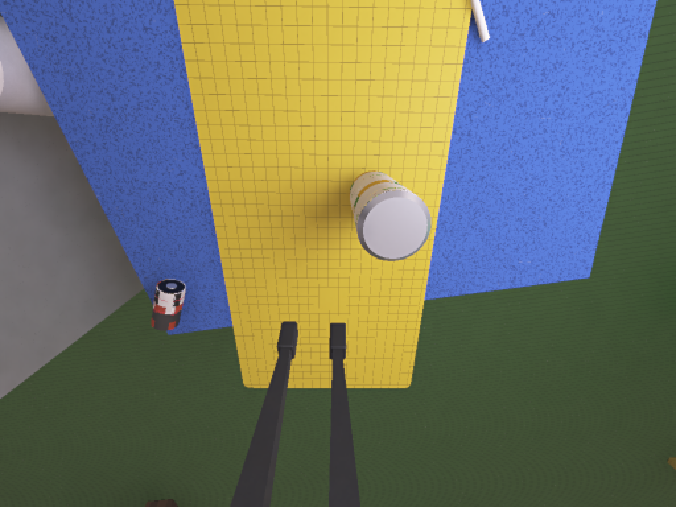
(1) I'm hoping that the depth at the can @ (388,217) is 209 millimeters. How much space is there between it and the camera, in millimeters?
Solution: Roughly 182 millimetres
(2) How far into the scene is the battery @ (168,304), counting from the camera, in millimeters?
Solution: Roughly 333 millimetres
